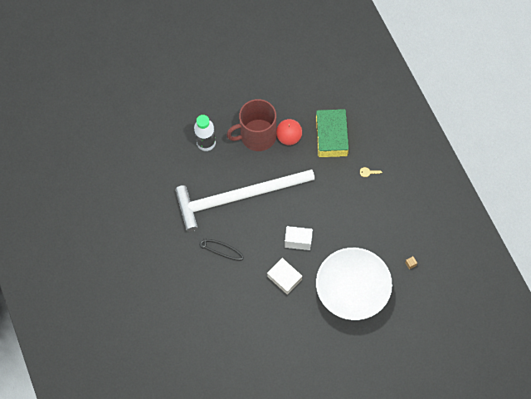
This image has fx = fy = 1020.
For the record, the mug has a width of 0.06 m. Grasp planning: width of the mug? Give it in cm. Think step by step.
True size ≈ 6.0 cm (your figure)
So the width is 6.0 cm.
